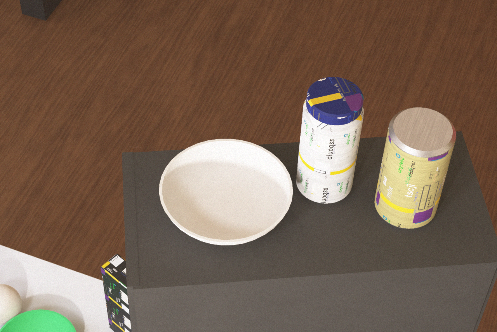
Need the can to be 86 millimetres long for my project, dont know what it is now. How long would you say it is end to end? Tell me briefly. Around 132 millimetres long.
